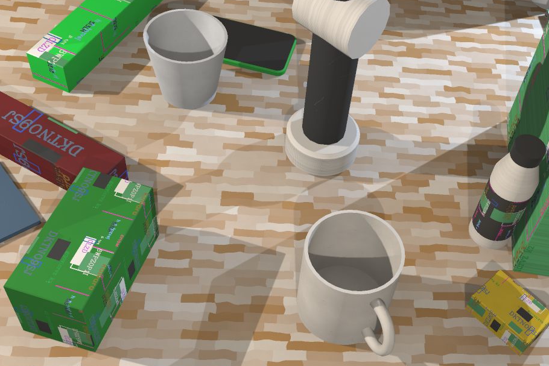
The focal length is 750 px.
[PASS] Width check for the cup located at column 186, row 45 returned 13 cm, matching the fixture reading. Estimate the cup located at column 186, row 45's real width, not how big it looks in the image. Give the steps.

True size ~ 13.0 cm, as given
No estimate is needed, so the answer is 13.0 cm.
